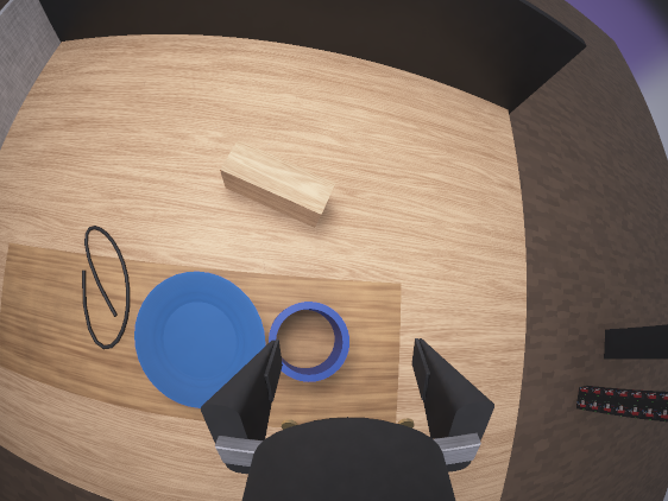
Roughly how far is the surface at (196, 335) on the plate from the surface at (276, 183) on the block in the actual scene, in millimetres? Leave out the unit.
213

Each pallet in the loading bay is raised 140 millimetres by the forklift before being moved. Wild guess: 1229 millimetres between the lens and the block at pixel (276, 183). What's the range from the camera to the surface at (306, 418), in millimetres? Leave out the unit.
367

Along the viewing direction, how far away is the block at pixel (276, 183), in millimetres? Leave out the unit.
365

